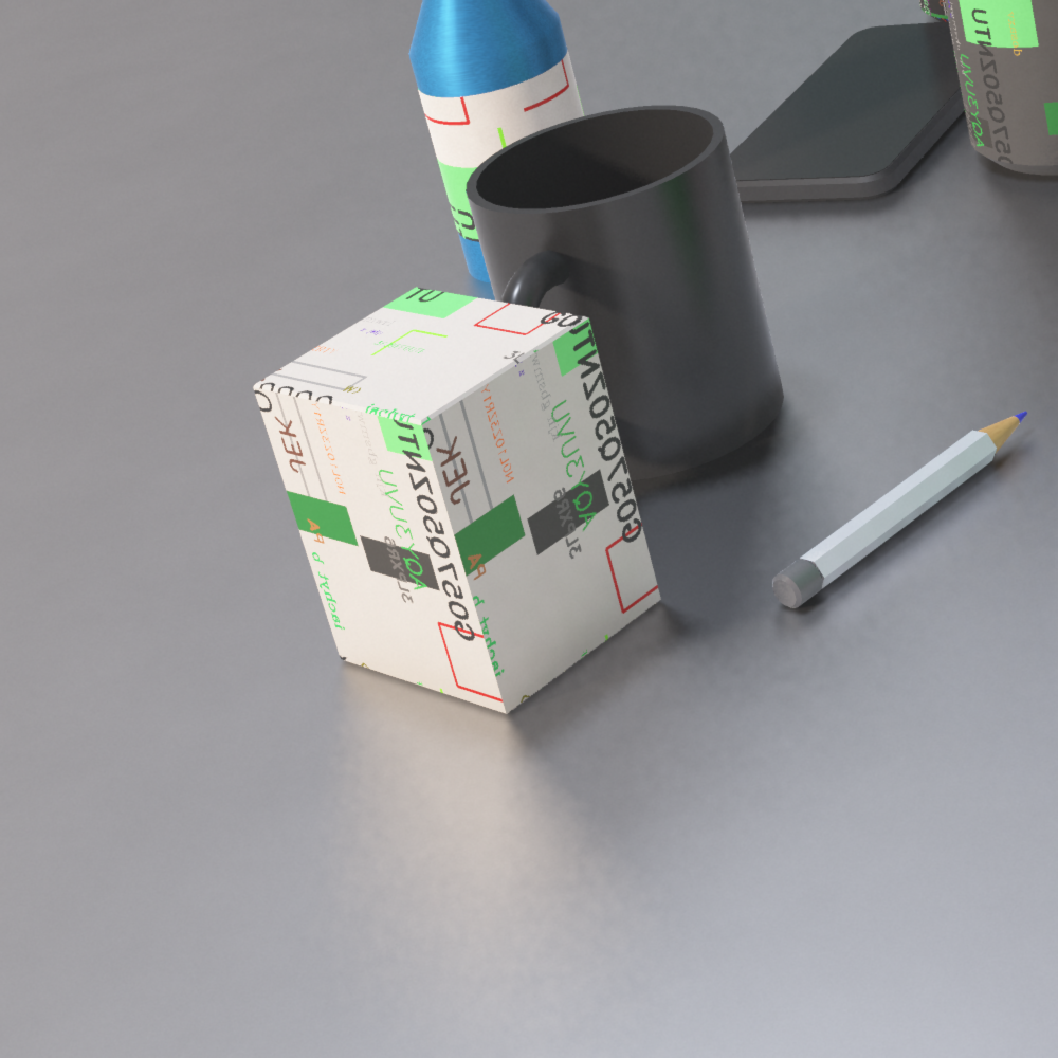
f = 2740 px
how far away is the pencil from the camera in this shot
Approx. 69 centimetres
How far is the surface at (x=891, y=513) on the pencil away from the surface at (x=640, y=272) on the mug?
Approx. 9.7 centimetres
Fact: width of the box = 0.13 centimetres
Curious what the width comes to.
0.13 centimetres can't be right. It looks like about 8.5 centimetres.
